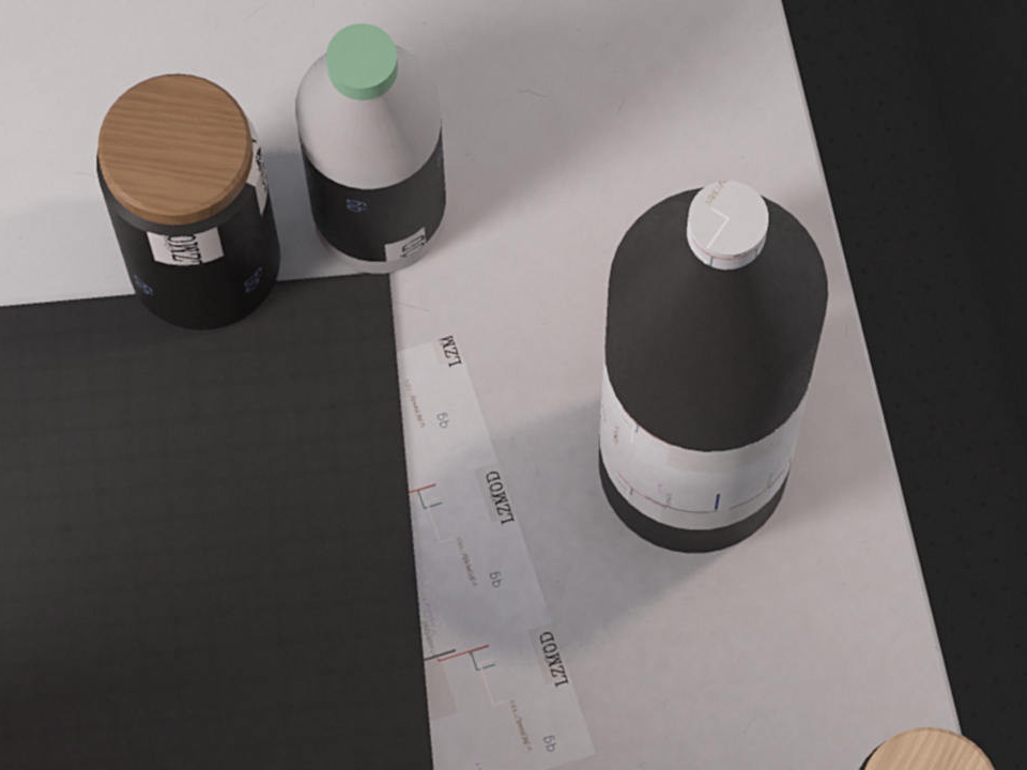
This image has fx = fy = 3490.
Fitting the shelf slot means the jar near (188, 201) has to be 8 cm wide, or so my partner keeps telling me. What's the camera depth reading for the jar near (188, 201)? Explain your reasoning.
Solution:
Real size ≈ 6.9 cm
Opposite edges: (111, 217), (267, 186)
Size in the image = √((267 − 111)² + (217 − 186)²) = 159 px
Depth = focal length × real size ÷ size in the image = 3490 × 6.9 ÷ 159 = 151.5 cm
